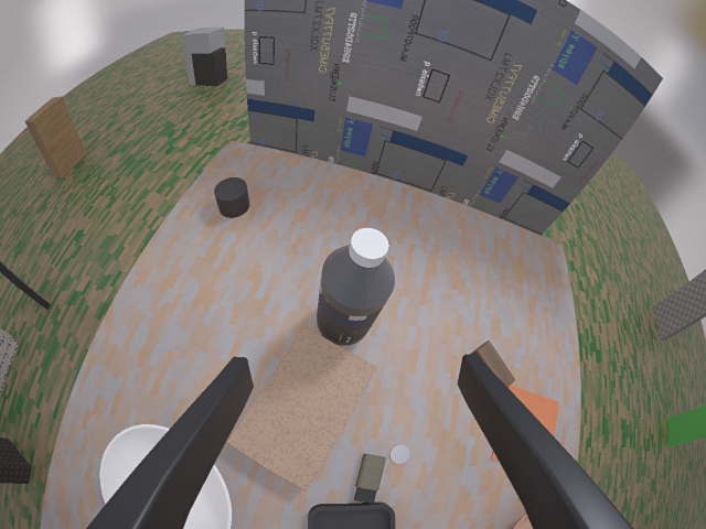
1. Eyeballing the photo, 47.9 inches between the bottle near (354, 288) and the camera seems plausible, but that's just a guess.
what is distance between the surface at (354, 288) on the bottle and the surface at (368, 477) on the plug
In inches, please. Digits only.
8.3
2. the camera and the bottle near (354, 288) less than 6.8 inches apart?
no
